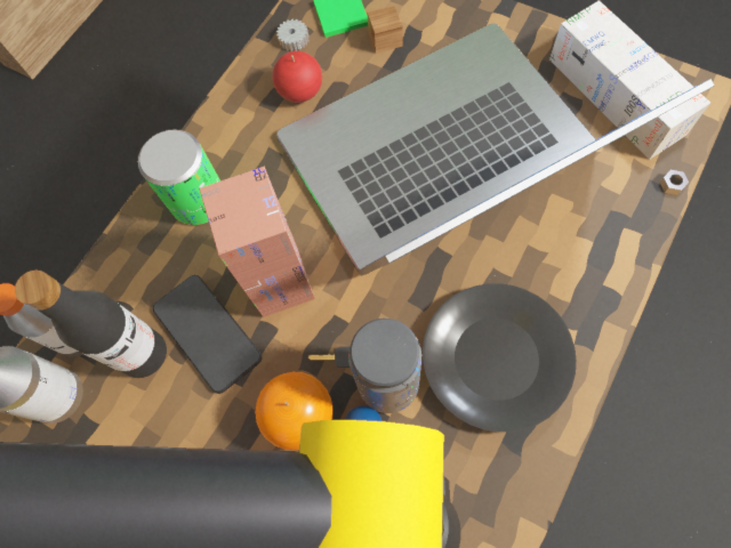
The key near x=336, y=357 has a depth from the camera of 71.1 centimeters.
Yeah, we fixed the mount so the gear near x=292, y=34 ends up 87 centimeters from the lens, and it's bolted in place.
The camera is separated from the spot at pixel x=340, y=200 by 77.4 centimeters.
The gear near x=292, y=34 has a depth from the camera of 87 centimeters.
